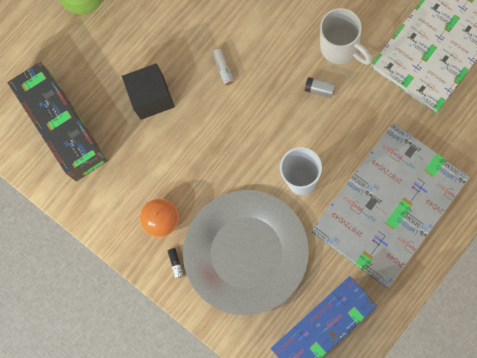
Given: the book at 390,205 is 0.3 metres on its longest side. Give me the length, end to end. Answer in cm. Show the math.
True span = 30.0 cm, as given
So the length is 30.0 cm.
